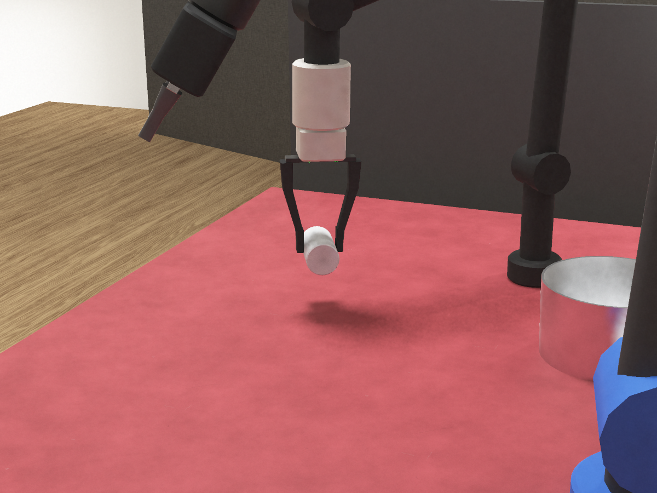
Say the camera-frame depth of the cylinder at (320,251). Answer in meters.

1.359 metres

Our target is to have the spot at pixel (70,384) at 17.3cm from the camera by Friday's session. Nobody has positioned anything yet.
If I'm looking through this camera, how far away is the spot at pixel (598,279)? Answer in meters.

1.347 metres

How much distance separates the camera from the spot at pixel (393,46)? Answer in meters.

1.931 metres

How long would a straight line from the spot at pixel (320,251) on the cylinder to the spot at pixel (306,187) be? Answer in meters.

0.74 metres

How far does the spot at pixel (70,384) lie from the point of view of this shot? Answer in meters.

1.224 metres

